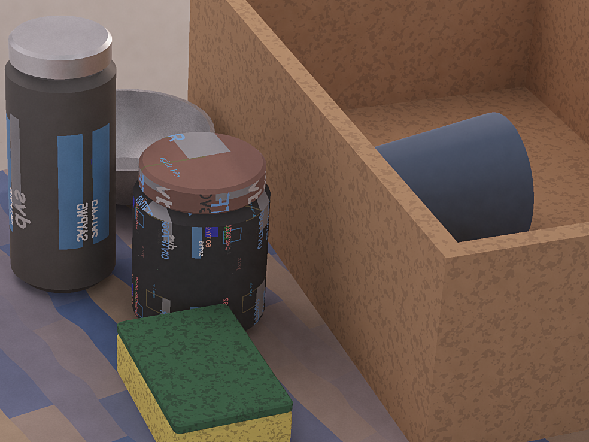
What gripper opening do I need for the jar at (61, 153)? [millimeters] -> 59mm
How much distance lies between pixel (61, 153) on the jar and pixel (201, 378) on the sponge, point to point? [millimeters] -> 155mm
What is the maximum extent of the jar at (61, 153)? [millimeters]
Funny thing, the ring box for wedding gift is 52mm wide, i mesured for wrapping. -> 156mm
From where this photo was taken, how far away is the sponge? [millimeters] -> 900mm
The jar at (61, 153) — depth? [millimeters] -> 970mm
